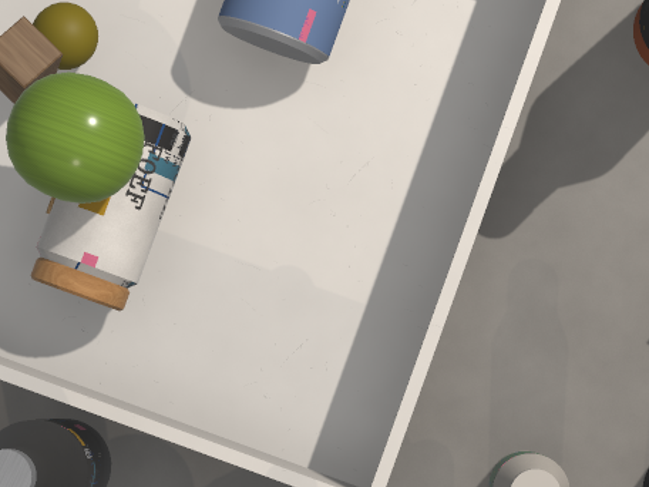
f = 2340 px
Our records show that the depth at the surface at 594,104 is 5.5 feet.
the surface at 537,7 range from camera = 5.5 feet
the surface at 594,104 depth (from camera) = 5.5 feet
